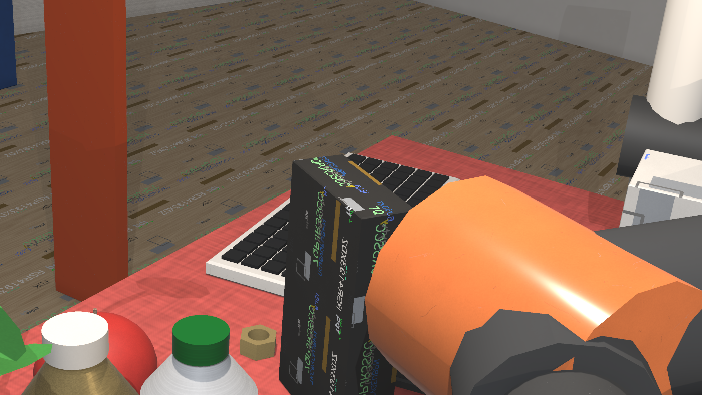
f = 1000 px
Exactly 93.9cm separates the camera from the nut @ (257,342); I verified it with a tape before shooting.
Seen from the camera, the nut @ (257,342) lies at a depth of 93.9cm.
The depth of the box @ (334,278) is 78.9cm.
